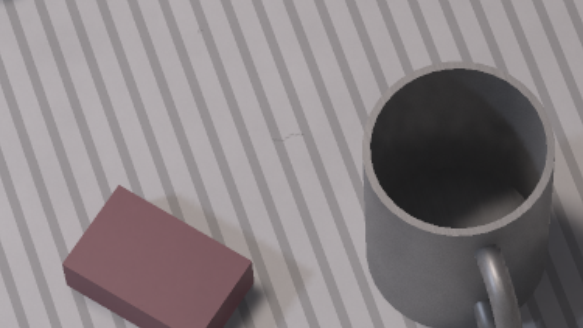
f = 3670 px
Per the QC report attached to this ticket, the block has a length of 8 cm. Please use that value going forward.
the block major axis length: 8 cm
